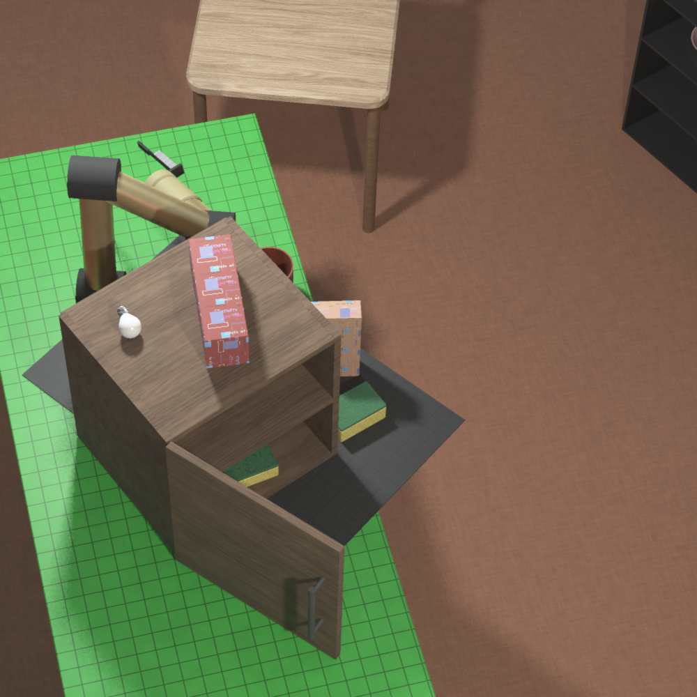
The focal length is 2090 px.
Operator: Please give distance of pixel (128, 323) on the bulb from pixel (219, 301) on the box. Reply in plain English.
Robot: That's roughly 0.15 m.
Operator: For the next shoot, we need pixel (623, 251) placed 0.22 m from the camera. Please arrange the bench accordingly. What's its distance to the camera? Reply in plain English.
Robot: Looks like 4.83 m.
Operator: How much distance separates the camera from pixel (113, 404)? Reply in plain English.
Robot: It's 3.41 m away.
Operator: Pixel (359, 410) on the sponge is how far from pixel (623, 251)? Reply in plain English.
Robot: They're about 1.34 m apart.
